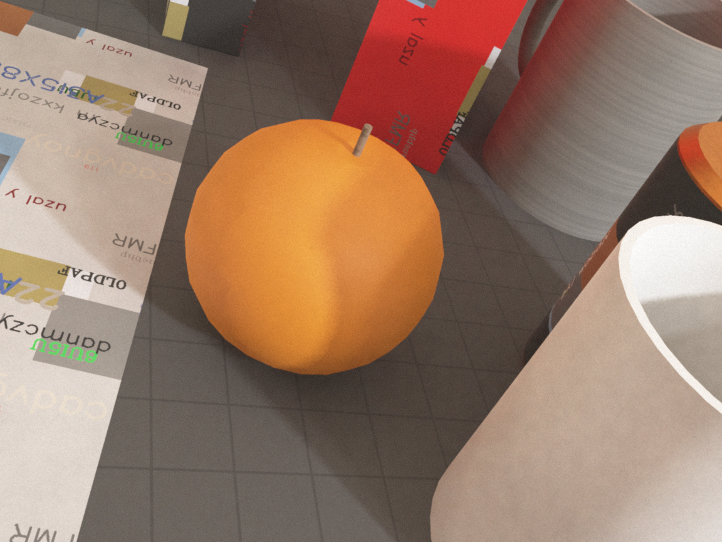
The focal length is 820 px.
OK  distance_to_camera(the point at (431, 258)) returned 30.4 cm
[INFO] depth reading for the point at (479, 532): 27.7 cm
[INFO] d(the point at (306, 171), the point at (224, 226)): 3.5 cm
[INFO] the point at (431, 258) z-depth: 30.4 cm
